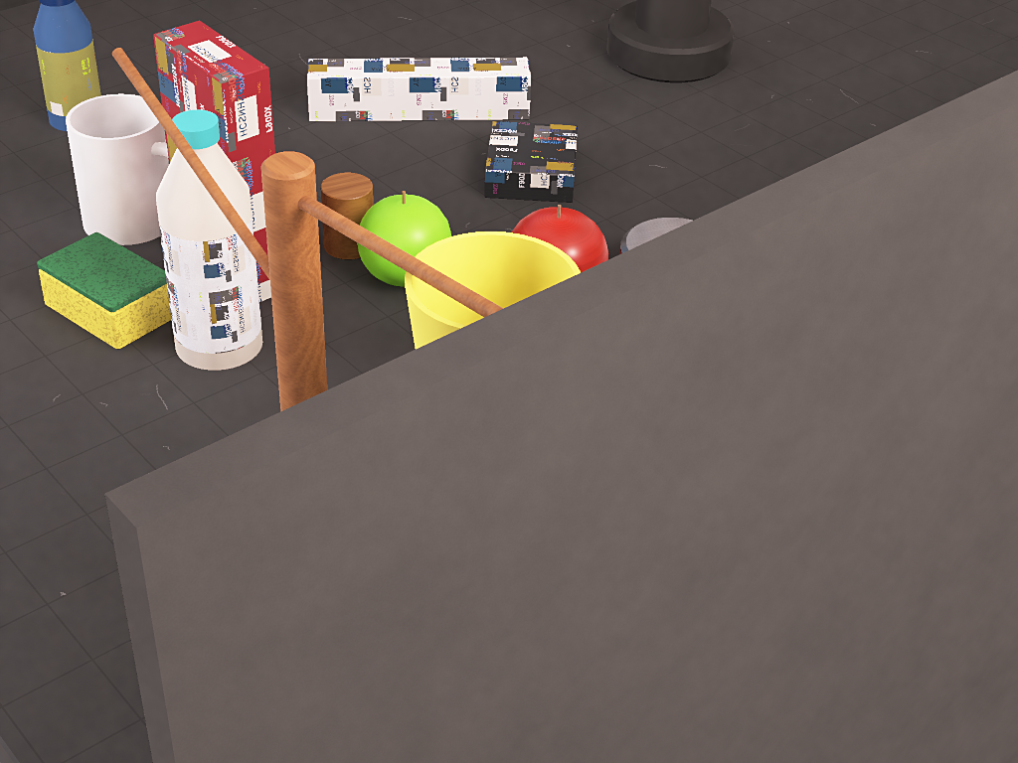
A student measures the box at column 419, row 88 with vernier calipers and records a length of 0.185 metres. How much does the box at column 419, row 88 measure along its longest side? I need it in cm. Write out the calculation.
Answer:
Physical size ≈ 18.5 cm (from the question)
There's nothing to calculate: the length is 18.5 cm.
